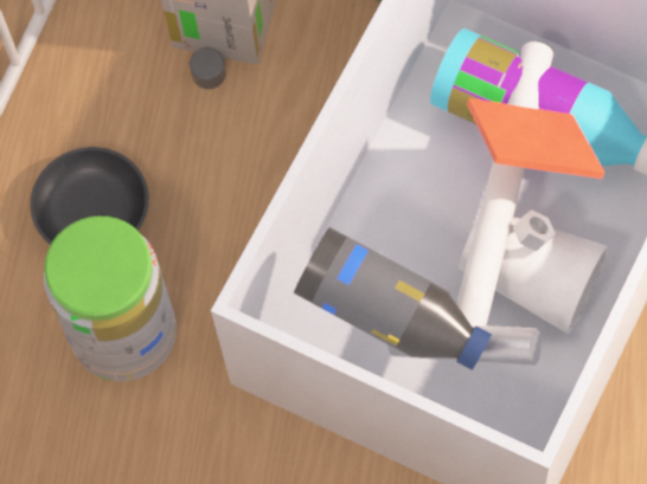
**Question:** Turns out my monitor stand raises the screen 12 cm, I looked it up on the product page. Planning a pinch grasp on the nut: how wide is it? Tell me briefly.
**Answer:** I'd estimate 3 cm.

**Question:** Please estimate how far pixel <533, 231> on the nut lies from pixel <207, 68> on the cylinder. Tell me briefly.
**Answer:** That's roughly 31 cm.

